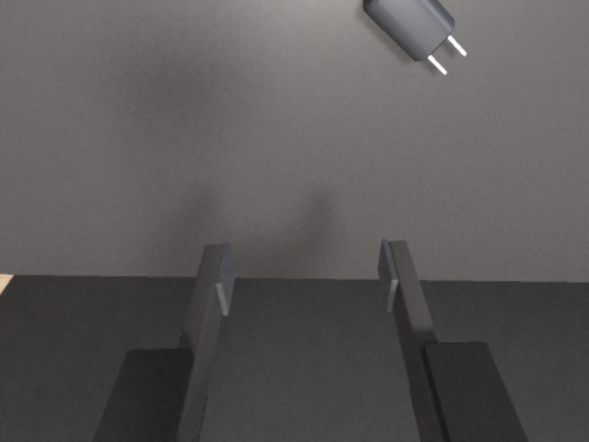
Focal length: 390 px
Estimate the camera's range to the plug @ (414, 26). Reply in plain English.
The camera sees the plug @ (414, 26) at a depth of 0.185 meters.

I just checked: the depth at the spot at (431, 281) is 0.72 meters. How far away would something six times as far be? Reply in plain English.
It works out to 4.32 meters.

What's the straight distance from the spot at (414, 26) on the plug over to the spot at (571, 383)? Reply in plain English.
The vector from the spot at (414, 26) on the plug to the spot at (571, 383) has a length of 0.635 meters.

